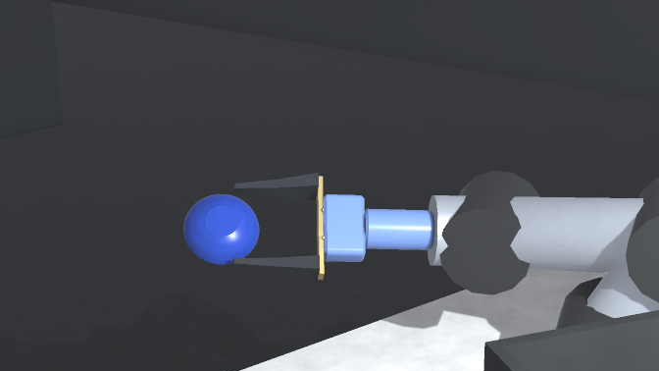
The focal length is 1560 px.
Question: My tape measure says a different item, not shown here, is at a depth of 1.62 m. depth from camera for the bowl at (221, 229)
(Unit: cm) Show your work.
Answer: Physical size ≈ 8.2 cm
Opposite edges: (183, 229), (258, 229)
Size in the image = 258 − 183 = 75 px
Distance from the camera = focal length × physical size / size in the image = 1560 × 8.2 / 75 = 170.6 cm
